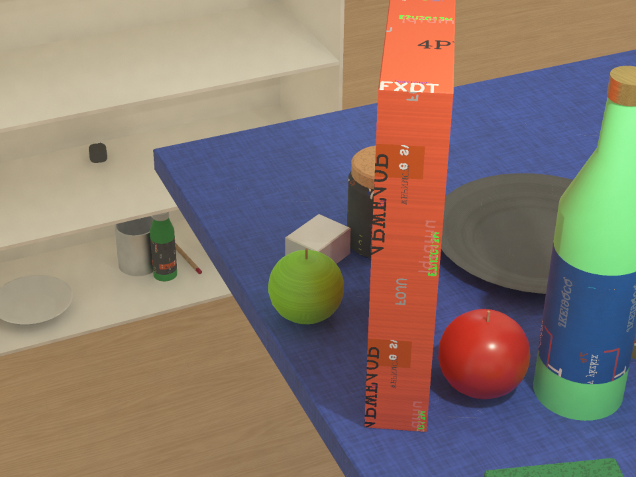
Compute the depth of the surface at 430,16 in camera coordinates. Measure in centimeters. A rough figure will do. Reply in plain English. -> Approximately 95 centimeters.
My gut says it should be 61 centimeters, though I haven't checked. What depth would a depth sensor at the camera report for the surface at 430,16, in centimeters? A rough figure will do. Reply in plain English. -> Looks like 95 centimeters.
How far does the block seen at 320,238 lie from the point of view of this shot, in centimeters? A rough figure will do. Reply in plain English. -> Its depth is about 120 centimeters.
